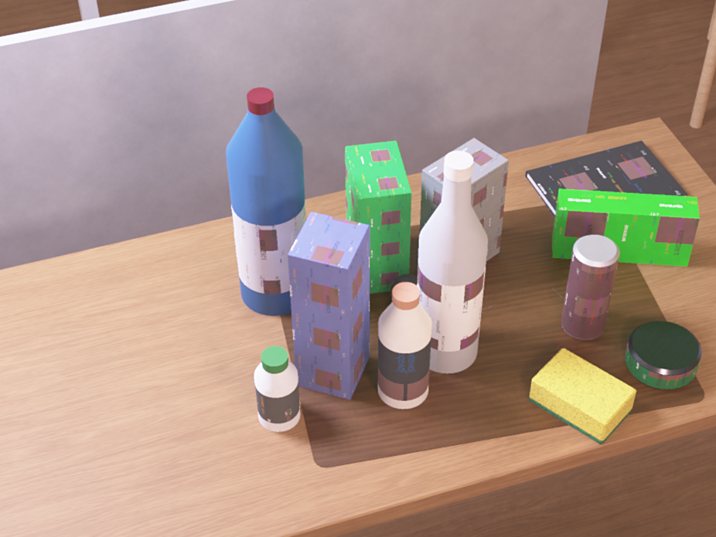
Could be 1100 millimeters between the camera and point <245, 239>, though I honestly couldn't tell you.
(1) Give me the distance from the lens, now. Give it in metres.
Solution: 1.47
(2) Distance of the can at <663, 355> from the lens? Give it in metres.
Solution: 1.46
